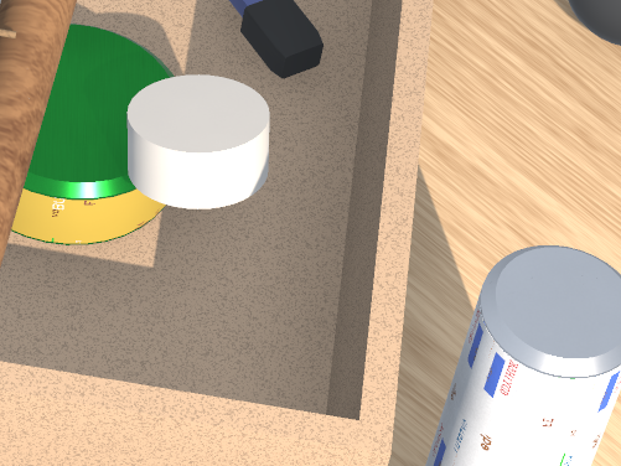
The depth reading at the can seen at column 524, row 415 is 98 cm.
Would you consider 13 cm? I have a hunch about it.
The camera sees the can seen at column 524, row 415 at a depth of 98 cm.
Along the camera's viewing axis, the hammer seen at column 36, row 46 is 104 cm out.
